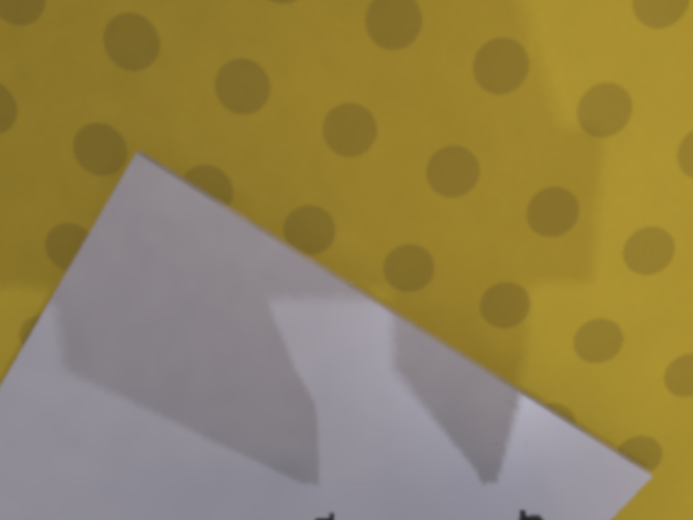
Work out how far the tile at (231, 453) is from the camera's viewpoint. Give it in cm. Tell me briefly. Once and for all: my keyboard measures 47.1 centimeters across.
Depth: 14.9 centimetres.

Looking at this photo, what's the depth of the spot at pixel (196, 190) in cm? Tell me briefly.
Around 13.2 centimetres.

